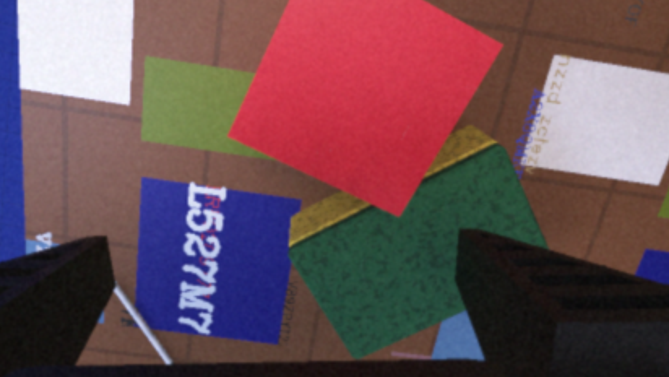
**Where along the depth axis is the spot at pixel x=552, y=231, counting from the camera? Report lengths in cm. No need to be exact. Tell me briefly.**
Maybe 23 cm.

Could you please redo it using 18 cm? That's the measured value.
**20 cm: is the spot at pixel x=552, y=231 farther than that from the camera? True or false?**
false

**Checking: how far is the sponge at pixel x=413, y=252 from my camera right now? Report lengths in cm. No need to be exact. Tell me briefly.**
The camera is 15 cm from the sponge at pixel x=413, y=252.

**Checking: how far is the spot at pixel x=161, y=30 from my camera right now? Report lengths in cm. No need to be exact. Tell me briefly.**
The depth is 15 cm.

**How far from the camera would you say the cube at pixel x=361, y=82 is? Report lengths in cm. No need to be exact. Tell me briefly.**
Depth: 11 cm.

